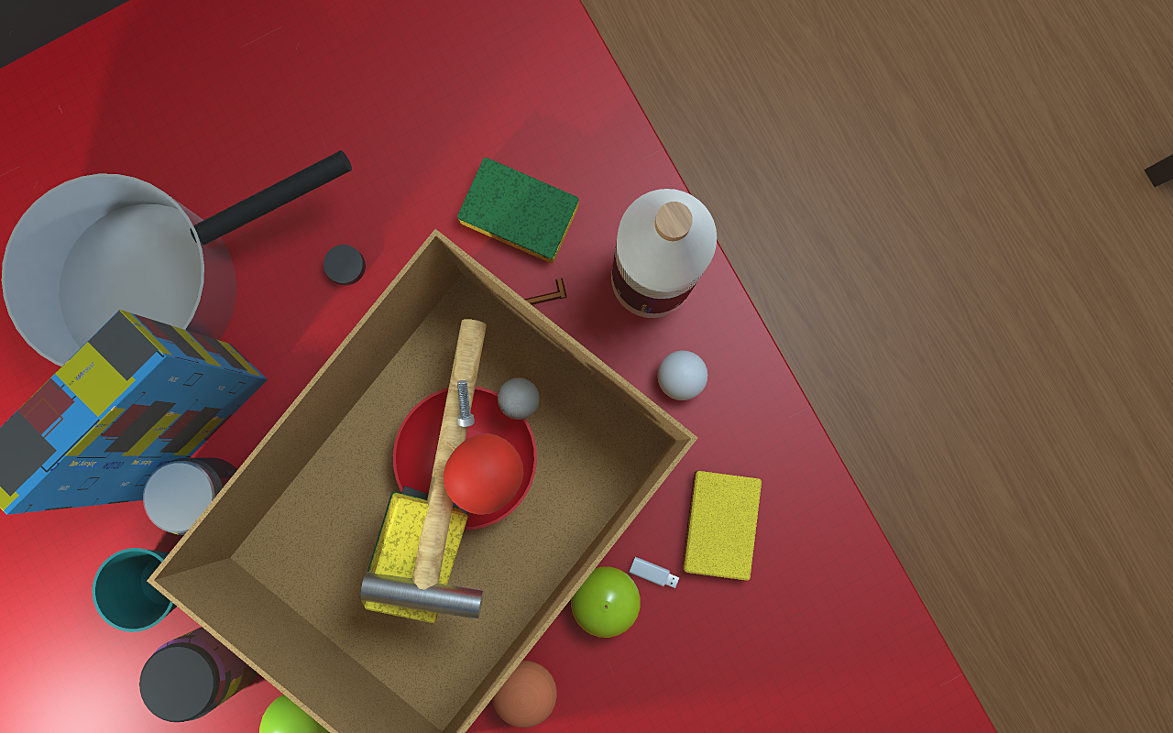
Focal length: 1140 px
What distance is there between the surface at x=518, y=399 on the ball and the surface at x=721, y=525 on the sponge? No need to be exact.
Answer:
roughly 10 inches
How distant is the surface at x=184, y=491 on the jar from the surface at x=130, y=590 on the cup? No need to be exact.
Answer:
roughly 6 inches
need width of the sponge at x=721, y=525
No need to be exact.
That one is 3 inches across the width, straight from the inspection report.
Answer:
3 inches
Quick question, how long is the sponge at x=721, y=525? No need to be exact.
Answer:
roughly 5 inches
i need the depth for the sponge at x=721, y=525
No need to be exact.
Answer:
roughly 51 inches
